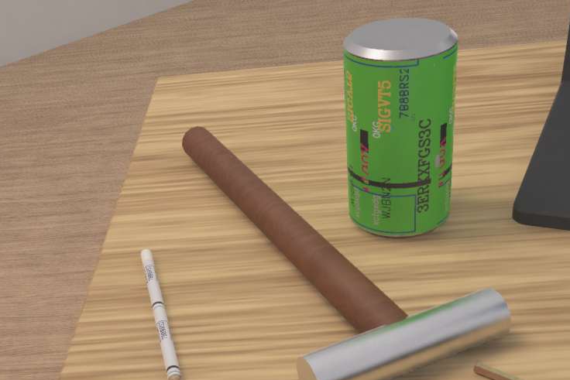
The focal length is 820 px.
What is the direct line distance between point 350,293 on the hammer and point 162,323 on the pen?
~4.2 inches
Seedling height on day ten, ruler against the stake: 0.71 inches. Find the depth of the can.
~18.6 inches
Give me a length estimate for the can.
~5.2 inches
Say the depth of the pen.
~18.2 inches
